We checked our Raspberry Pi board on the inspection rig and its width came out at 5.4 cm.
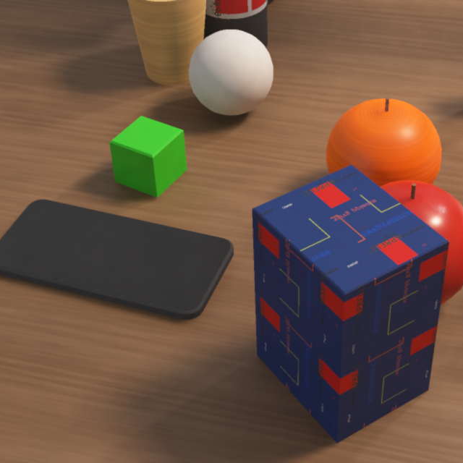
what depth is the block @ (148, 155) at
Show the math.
Actual span: about 6.2 cm
Endpoints: (109, 142), (186, 169)
Span in the image = sqrt((186 - 109)^2 + (169 - 142)^2) = 82 px
Focal length: about 980 px
Distance from the camera = focal length * actual span / span in the image = 980 * 6.2 / 82 = 74.1 cm
